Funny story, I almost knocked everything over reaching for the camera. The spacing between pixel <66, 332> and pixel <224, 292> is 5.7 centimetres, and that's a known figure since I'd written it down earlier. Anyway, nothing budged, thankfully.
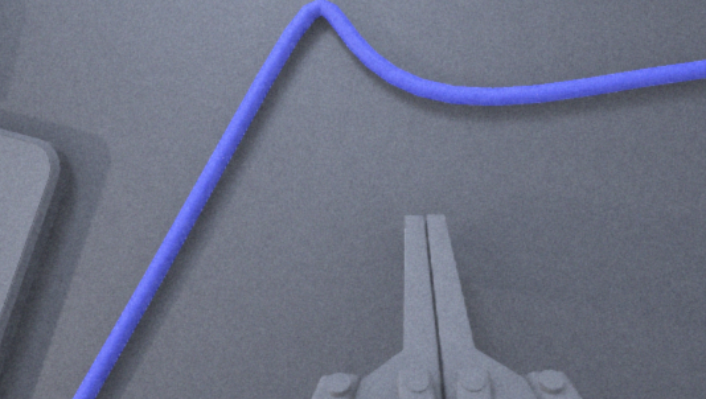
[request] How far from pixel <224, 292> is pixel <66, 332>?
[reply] 5.7 centimetres
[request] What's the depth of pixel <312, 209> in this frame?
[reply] 20.4 centimetres
